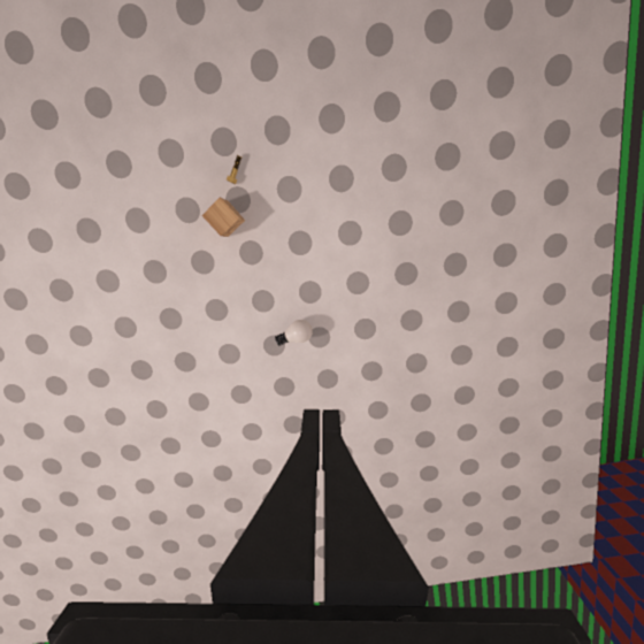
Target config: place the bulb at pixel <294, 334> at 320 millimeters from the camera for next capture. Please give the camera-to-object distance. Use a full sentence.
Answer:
The z-distance from the camera to the bulb at pixel <294, 334> is 322 millimeters.
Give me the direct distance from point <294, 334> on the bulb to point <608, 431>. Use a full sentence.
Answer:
From point <294, 334> on the bulb to point <608, 431> it is 1407 millimeters.
